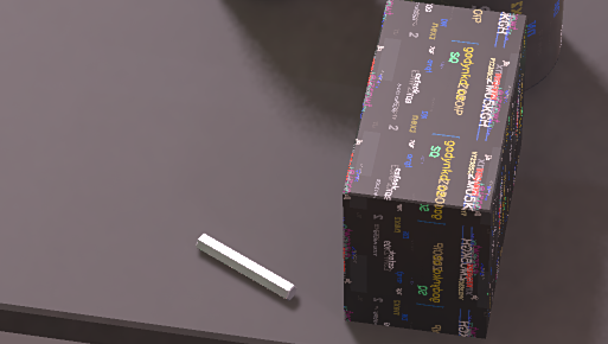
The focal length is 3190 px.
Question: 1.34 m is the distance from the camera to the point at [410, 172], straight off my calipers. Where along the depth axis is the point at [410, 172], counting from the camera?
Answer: 1.34 m

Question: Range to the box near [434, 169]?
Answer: 1.34 m

